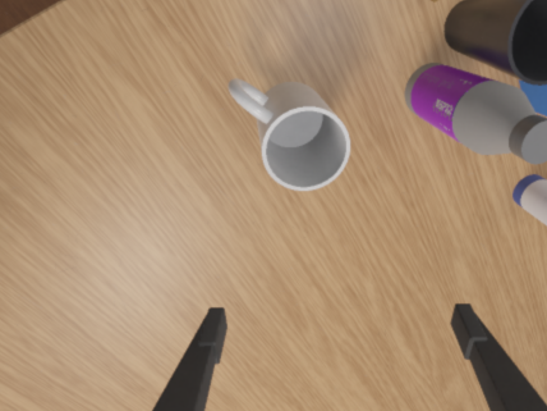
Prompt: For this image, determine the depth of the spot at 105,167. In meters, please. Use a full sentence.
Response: The range from the camera to the spot at 105,167 is 0.368m.

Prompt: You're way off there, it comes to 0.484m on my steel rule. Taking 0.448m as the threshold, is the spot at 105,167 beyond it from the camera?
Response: Yes

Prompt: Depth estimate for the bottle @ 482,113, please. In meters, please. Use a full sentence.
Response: The bottle @ 482,113 has a depth from the camera of 0.321m.

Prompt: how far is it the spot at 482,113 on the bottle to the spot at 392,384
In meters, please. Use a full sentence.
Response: The vector from the spot at 482,113 on the bottle to the spot at 392,384 has a length of 0.626m.

